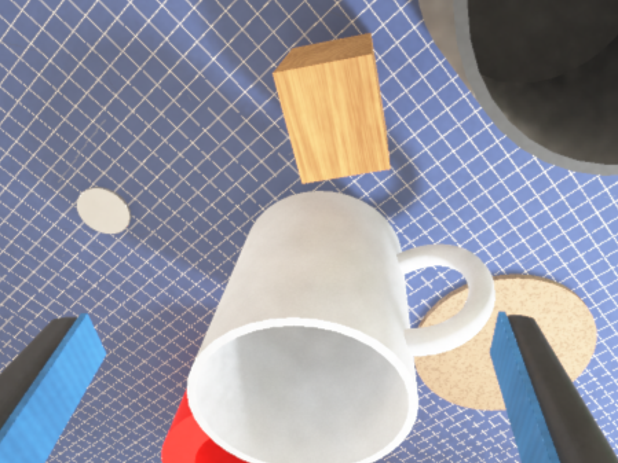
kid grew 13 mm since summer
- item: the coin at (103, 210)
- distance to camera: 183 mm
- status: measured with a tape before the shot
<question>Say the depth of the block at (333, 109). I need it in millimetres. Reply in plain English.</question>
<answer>119 mm.</answer>
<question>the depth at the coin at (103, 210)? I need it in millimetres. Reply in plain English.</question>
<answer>I'll go with the given 183 mm.</answer>
